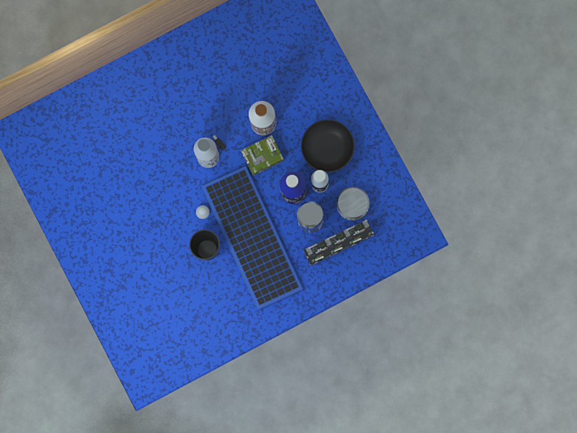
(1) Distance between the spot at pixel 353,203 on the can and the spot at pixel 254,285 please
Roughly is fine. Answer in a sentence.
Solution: It comes to 0.3 m.
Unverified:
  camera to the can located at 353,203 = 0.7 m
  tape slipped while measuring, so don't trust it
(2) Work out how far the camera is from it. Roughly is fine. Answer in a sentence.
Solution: I'd estimate 5.1 m.
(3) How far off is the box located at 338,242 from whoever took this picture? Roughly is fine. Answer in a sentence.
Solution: I'd estimate 5 m.
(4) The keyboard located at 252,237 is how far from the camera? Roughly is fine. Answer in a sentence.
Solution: The keyboard located at 252,237 sits about 5.1 m away.
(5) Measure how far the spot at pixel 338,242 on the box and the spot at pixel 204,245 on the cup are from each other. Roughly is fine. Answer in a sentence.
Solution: They're about 0.4 m apart.
